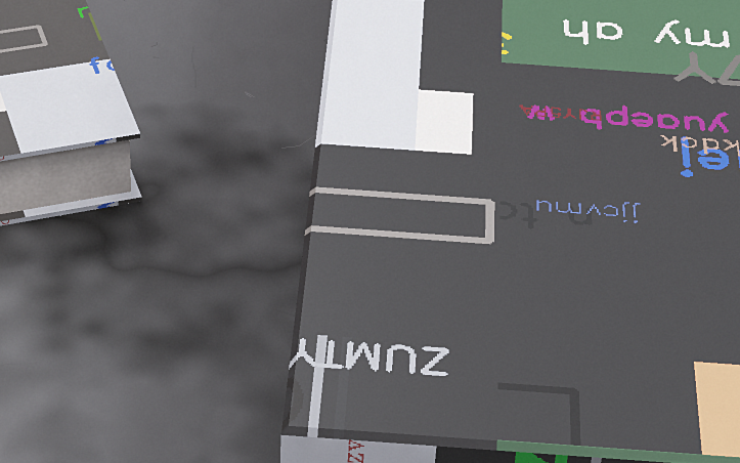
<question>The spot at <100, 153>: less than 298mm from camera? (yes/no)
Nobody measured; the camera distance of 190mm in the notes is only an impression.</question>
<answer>no</answer>
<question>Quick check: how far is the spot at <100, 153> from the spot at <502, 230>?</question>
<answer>125mm</answer>
